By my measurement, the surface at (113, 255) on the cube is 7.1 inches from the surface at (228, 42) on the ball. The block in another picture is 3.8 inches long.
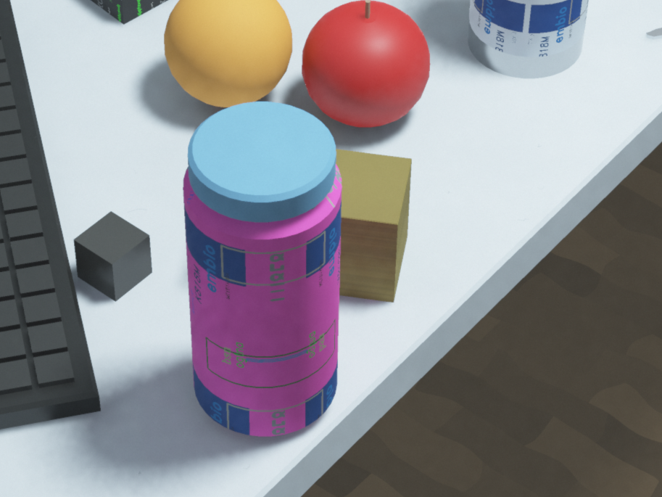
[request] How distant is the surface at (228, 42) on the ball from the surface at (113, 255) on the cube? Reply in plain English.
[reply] I get 7.1 inches.
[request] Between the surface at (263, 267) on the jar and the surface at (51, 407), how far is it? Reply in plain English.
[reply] I get 7.4 inches.
